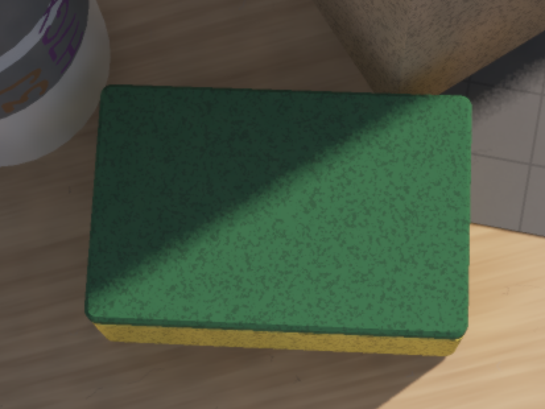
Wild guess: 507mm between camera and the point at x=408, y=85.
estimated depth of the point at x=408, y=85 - 388mm
